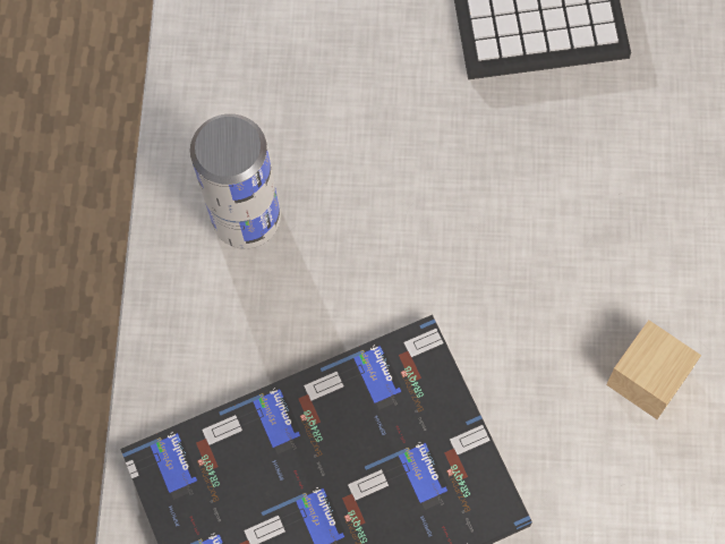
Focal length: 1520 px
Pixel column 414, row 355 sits 1109 mm from the camera.
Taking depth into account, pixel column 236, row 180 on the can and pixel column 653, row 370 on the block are 322 mm apart.
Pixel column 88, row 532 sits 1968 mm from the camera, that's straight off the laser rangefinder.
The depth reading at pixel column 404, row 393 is 1099 mm.
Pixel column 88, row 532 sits 1968 mm from the camera.
